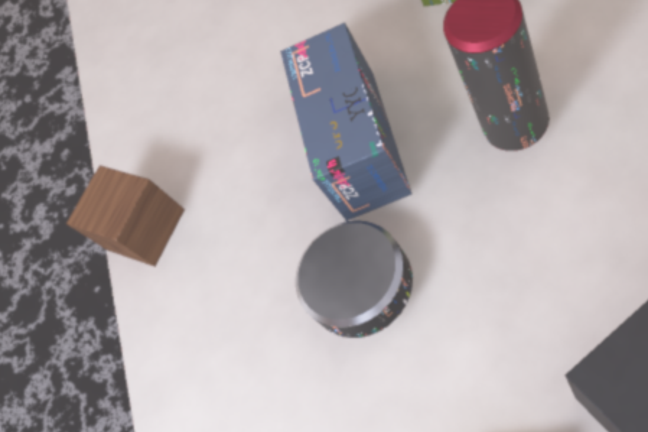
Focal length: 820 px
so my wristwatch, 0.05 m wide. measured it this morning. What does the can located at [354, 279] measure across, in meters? around 0.08 m
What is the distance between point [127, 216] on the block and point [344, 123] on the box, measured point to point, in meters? around 0.2 m
